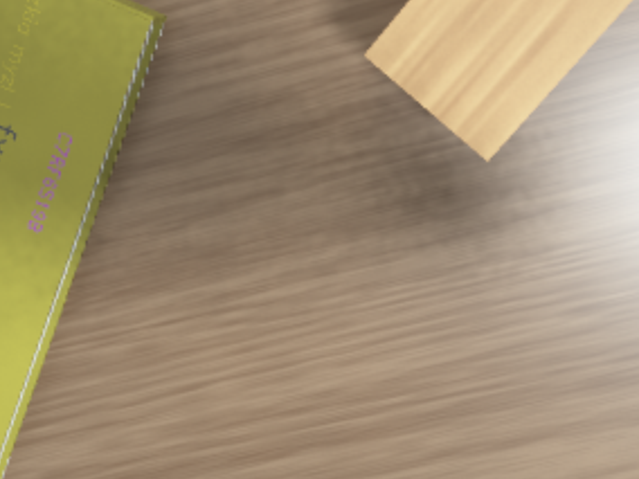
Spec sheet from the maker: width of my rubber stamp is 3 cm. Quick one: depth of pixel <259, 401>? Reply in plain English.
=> The distance from the camera to pixel <259, 401> is 25.1 cm.
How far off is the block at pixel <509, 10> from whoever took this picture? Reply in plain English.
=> The distance between the lens and the block at pixel <509, 10> is 18.2 cm.
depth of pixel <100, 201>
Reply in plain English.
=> The camera sees pixel <100, 201> at a depth of 24.2 cm.
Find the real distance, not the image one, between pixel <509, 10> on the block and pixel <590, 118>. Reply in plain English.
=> A straight line from pixel <509, 10> on the block to pixel <590, 118> would be 5 cm long.
